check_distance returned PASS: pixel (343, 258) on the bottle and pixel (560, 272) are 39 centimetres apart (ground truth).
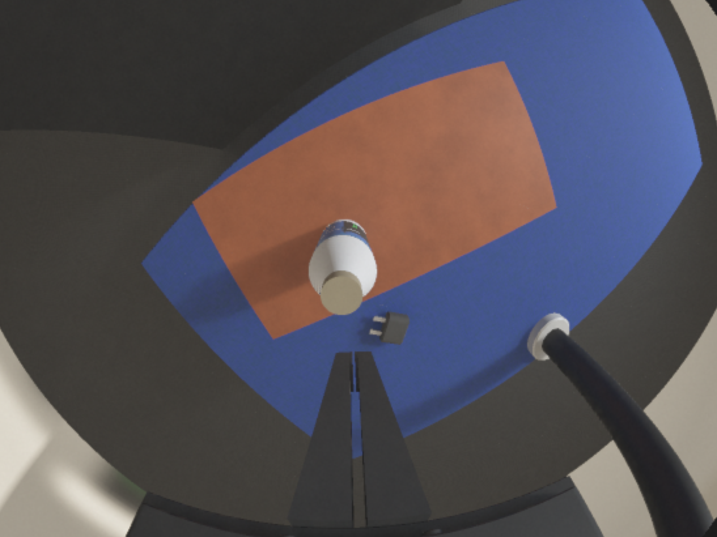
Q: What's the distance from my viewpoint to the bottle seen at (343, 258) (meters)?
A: 0.216
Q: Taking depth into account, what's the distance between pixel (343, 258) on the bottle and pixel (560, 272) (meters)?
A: 0.39
